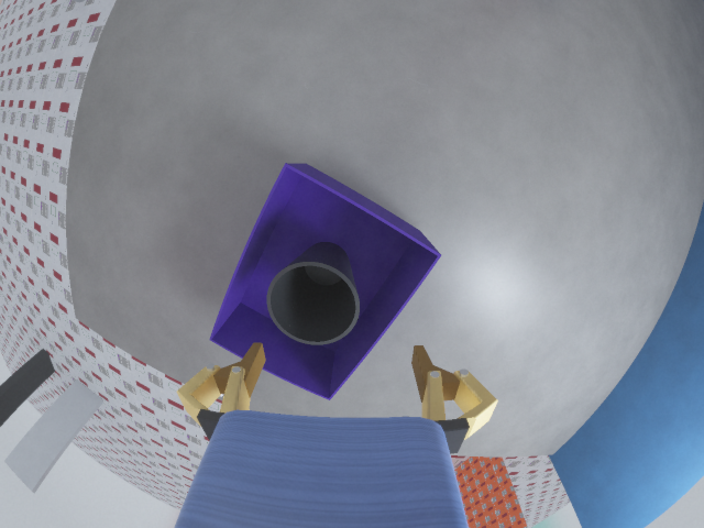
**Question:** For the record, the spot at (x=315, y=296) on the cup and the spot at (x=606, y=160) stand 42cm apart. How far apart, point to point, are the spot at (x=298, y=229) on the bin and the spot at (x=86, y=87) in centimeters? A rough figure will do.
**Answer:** 42cm.

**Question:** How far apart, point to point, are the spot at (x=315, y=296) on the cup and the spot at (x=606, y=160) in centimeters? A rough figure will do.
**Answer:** 42cm.

